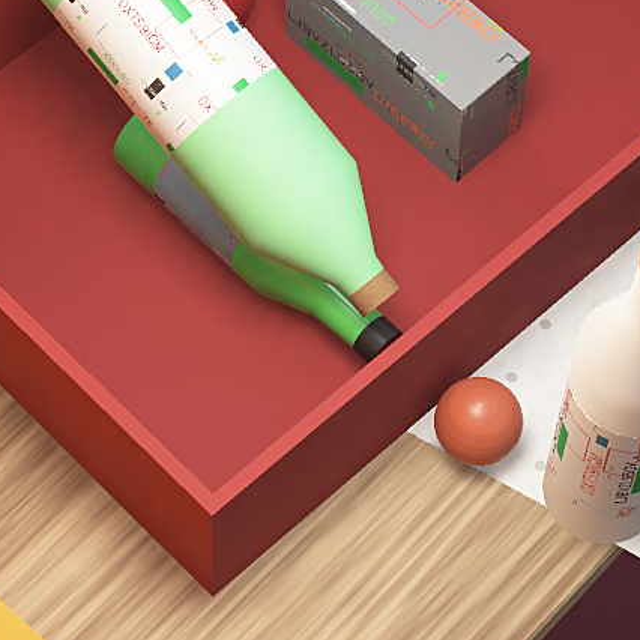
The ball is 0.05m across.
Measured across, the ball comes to 0.05m.
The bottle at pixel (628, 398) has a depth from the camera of 1.38m.
